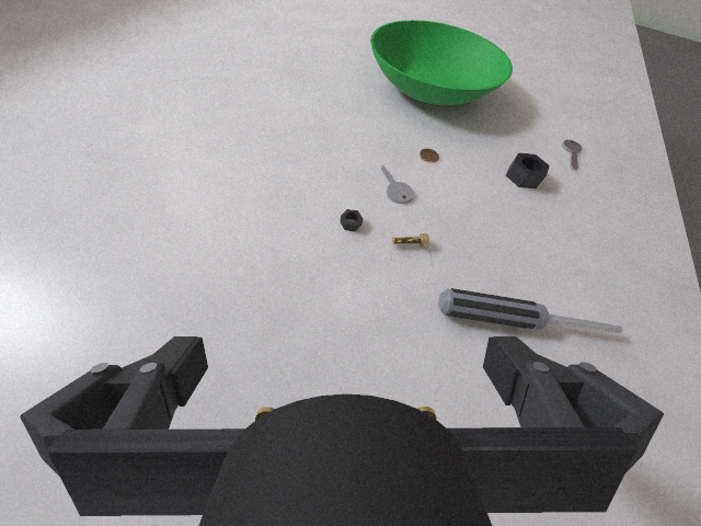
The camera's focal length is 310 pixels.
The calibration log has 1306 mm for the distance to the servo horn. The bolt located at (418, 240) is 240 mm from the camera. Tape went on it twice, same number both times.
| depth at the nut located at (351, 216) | 252 mm |
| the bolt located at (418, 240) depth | 240 mm |
